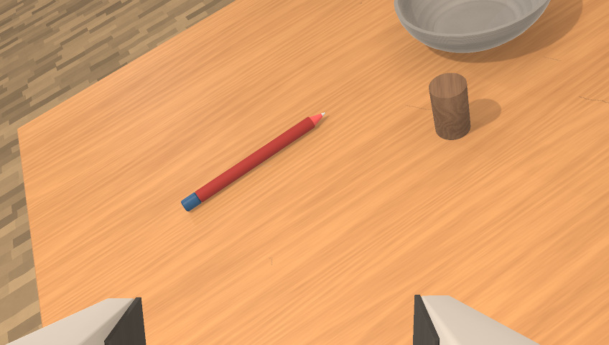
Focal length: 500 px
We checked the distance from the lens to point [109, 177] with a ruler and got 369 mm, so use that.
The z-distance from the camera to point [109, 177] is 369 mm.
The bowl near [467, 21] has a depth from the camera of 350 mm.
